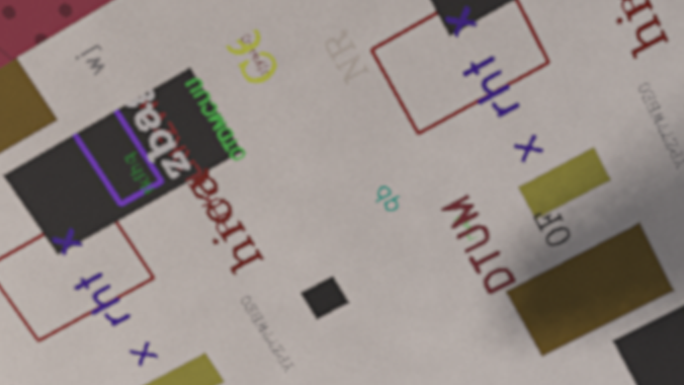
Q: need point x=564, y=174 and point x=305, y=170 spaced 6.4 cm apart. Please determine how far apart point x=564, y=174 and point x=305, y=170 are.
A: It's about 5.7 cm.
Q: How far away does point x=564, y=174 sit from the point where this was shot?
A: 21.2 cm.
